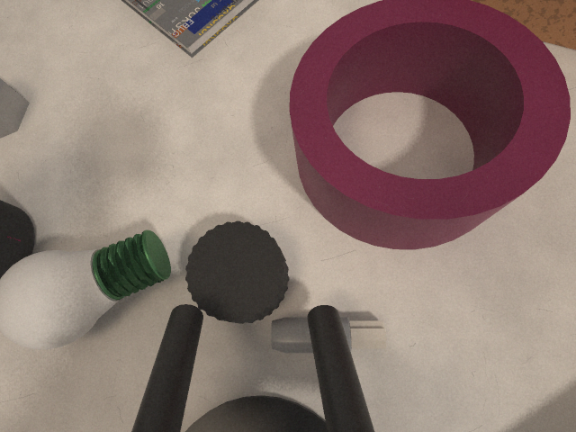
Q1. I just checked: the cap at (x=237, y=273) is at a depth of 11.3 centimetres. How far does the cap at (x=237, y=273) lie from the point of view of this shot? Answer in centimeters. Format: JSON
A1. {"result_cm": 11.3}

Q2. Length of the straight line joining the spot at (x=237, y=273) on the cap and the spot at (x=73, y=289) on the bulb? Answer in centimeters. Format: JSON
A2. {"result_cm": 5.1}

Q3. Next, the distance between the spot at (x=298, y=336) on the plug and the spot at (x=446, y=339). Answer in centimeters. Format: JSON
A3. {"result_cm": 4.8}

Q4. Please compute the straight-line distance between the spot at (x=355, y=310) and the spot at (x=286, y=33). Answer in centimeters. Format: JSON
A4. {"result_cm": 12.7}

